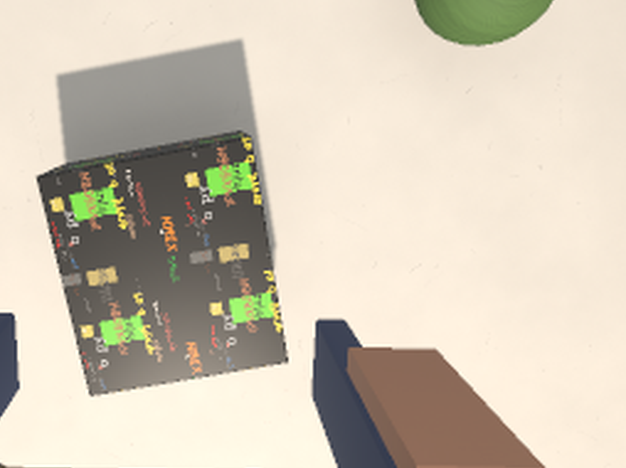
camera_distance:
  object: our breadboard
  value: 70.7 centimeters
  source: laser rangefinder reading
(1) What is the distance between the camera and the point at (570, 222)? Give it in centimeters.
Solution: ~36.1 centimeters.
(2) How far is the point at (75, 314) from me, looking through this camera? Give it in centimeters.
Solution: ~24.8 centimeters.
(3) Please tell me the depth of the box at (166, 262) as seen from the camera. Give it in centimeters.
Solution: ~25.2 centimeters.
